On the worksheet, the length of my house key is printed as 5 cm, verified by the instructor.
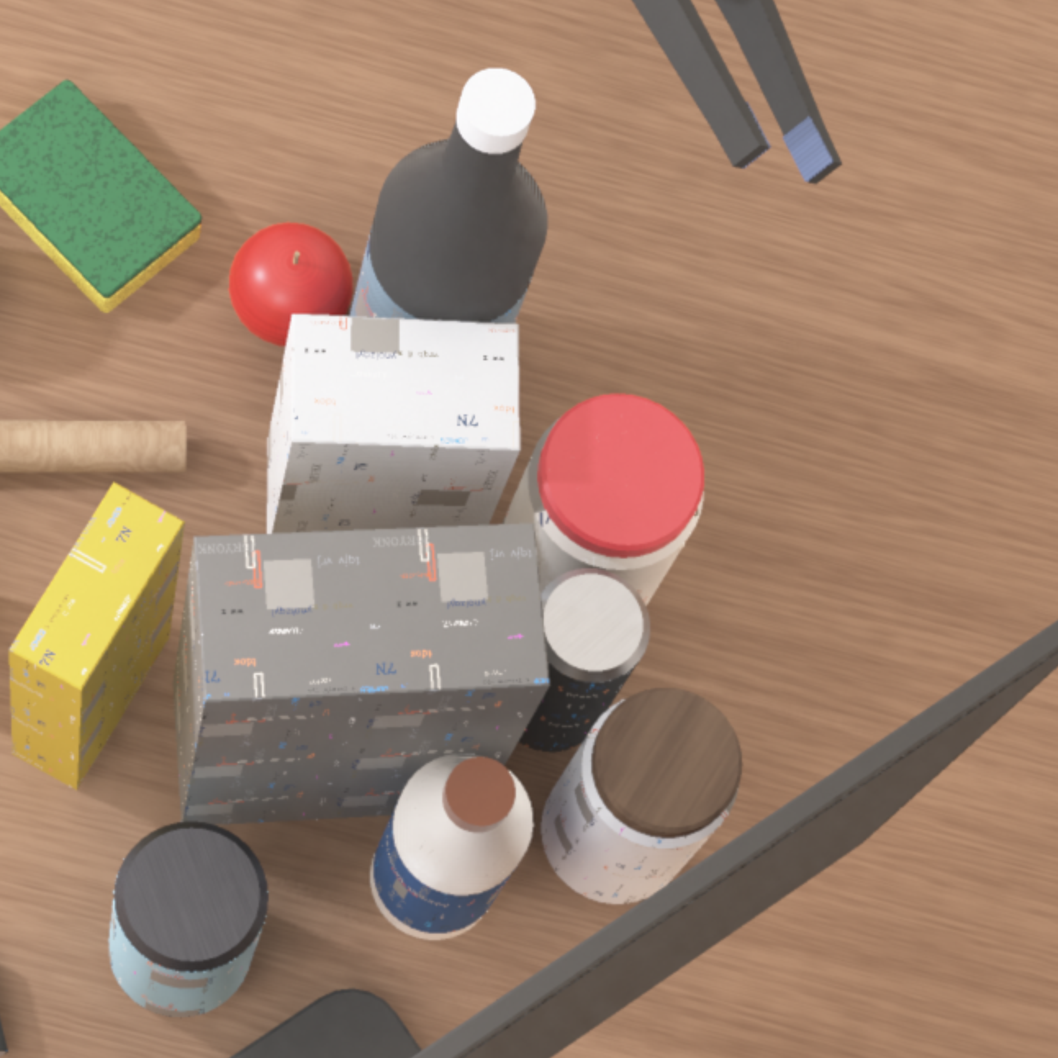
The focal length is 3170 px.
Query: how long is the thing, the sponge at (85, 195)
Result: 10 cm
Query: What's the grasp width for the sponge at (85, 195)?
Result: 7 cm
